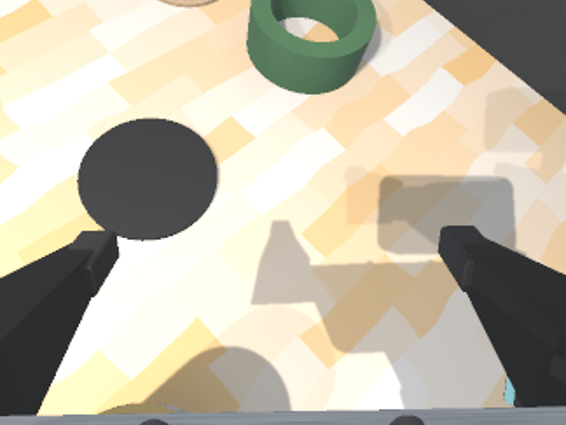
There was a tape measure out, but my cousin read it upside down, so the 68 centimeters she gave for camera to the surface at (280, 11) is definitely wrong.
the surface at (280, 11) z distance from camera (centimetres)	41.8
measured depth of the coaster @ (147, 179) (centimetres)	34.5
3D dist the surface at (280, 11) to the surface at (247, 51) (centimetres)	5.2
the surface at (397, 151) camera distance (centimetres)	39.3
